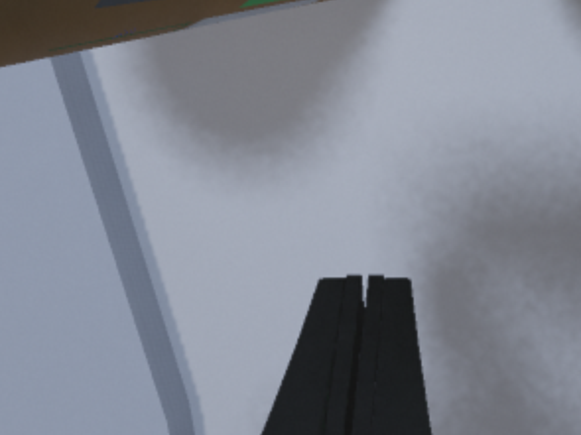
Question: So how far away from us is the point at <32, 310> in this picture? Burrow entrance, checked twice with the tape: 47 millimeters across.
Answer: Estimated at 288 millimeters.

